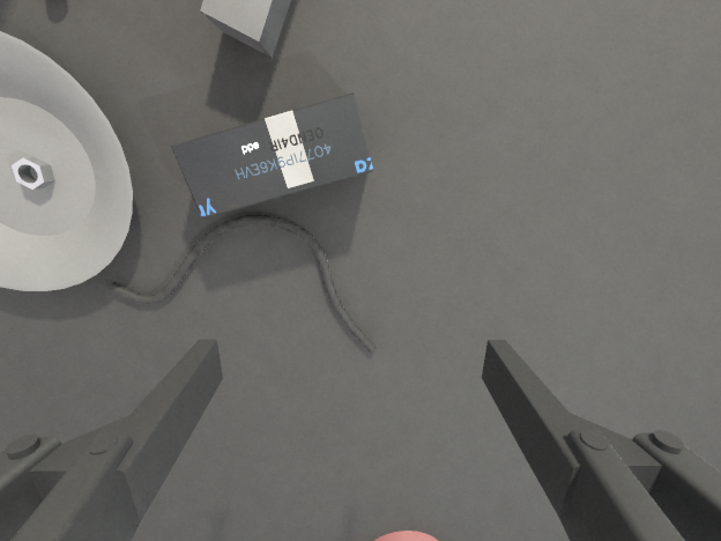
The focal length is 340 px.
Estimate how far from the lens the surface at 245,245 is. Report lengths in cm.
23.8

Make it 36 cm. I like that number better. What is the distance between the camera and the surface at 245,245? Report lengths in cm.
23.8

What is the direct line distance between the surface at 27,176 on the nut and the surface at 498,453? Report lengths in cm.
41.4

